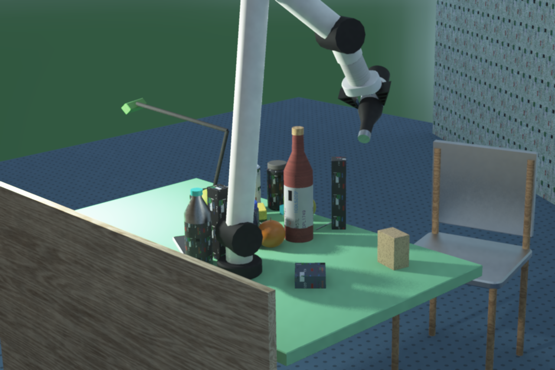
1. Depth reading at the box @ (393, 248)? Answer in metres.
2.39
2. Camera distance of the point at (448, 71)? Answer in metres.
7.21
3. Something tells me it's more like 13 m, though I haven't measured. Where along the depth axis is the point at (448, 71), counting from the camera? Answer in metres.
7.21
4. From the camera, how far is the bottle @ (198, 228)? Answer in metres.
2.41
